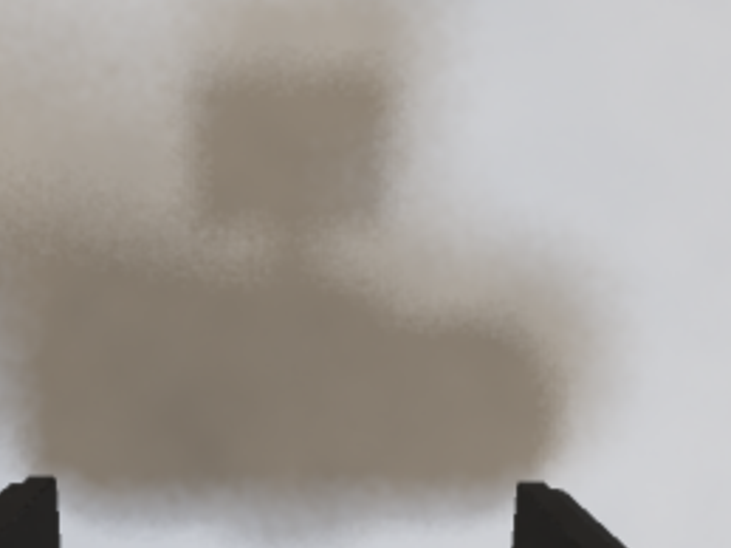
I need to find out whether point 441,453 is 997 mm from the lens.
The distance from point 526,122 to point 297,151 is 61 mm.
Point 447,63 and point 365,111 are 24 mm apart.
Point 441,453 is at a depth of 175 mm.
